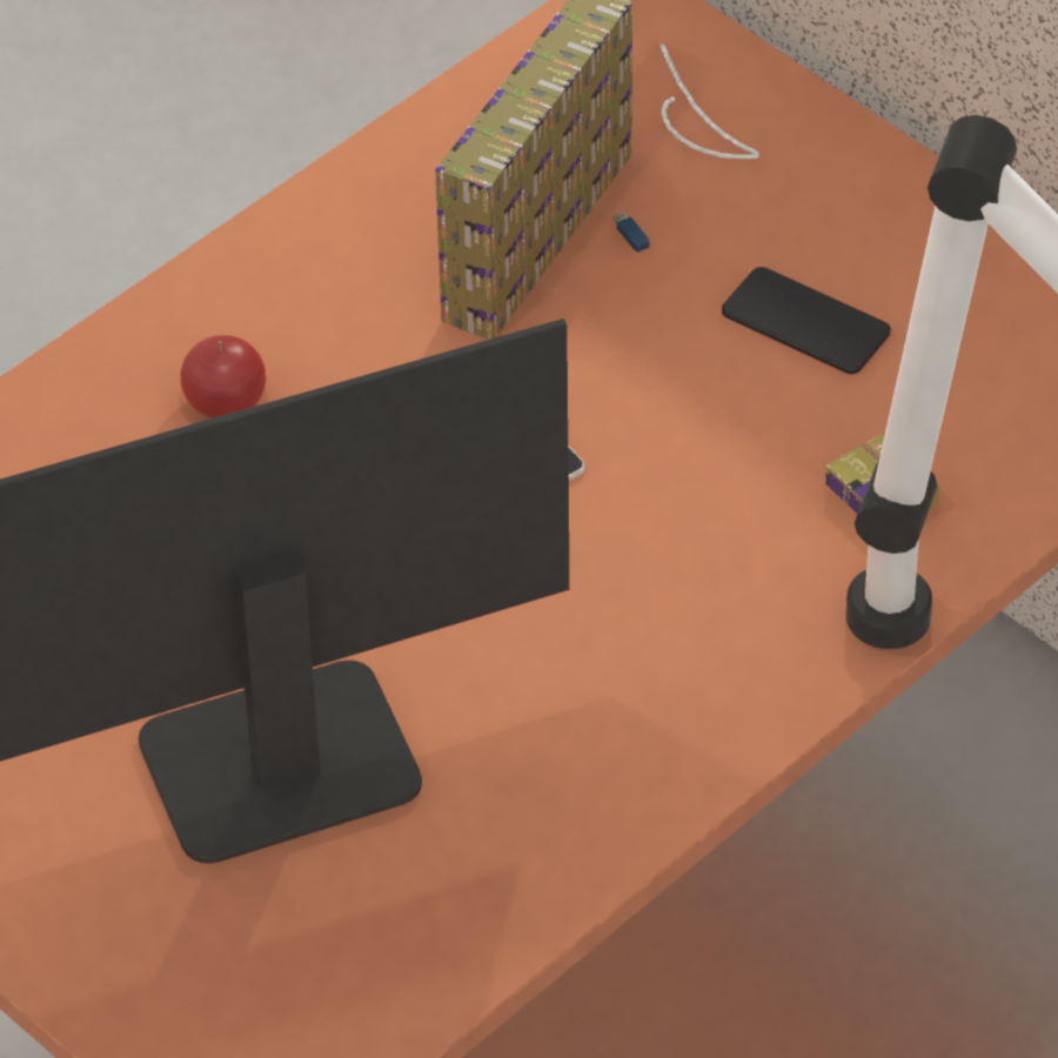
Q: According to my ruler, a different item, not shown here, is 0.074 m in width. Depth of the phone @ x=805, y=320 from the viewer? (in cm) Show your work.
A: Real span ≈ 15.2 cm
Endpoints: (737, 288), (874, 351)
Span in the image = √((874 - 737)² + (351 - 288)²) = 151 px
Focal length ≈ 4720 px
Distance = focal length · real span / span in the image = 4720 · 15.2 / 151 = 475.1 cm
